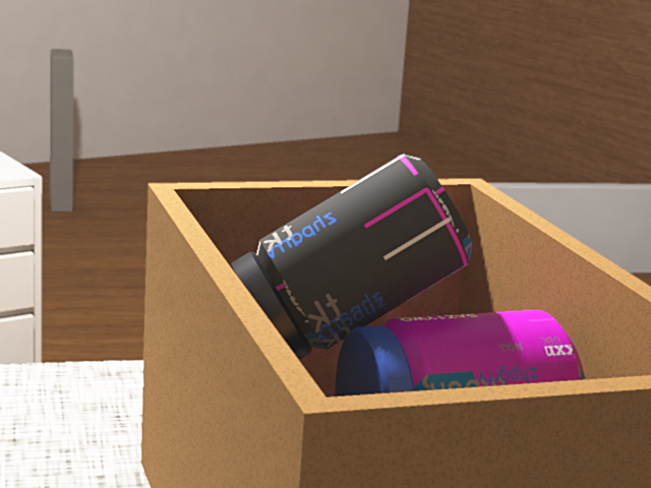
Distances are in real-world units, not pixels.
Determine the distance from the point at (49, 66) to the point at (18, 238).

The distance is about 2148 mm.

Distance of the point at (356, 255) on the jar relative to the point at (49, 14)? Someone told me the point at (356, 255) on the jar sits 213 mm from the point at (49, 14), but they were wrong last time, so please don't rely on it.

I get 3504 mm.

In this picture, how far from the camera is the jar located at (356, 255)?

I'd say 609 mm.

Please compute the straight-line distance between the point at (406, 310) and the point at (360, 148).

approx 3764 mm

